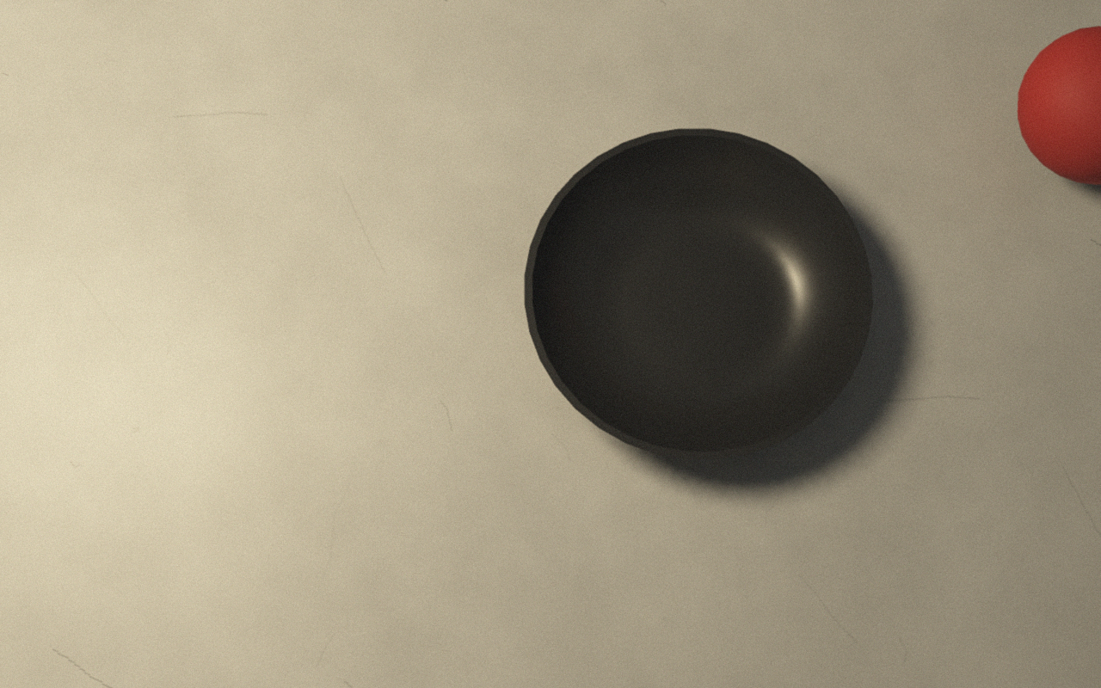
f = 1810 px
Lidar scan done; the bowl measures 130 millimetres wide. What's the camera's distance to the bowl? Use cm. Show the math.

Real size ~ 13.0 cm (given)
Opposite edges: (524, 293), (871, 293)
Size in pixels = 871 - 524 = 347 px
Depth = focal length * real size / size in pixels = 1810 * 13.0 / 347 = 67.8 cm
